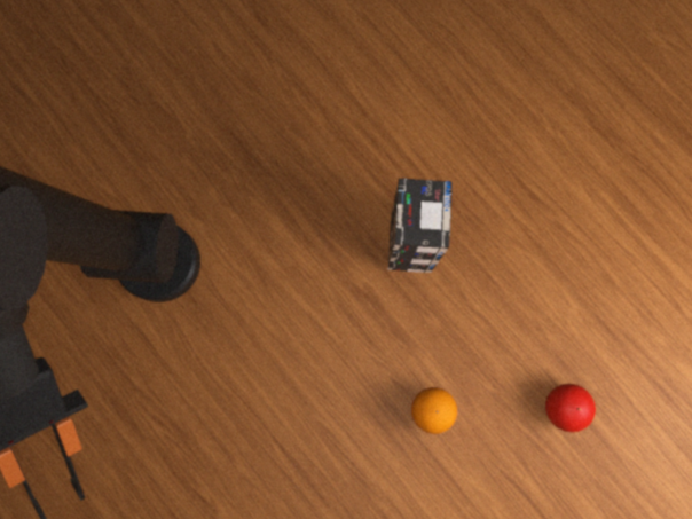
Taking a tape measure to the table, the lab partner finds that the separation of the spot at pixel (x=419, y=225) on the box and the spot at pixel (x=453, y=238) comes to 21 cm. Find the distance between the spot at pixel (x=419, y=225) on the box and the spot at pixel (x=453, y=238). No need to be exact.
21 cm

